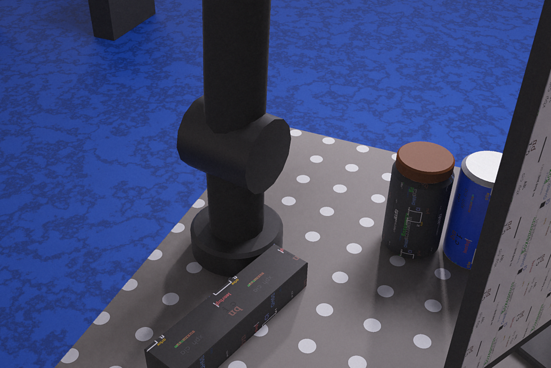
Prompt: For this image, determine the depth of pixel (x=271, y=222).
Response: It's about 71.8 cm away.

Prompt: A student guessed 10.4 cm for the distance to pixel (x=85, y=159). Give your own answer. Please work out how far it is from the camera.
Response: Roughly 205.7 cm.

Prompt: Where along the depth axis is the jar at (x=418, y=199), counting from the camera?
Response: Depth: 66.8 cm.

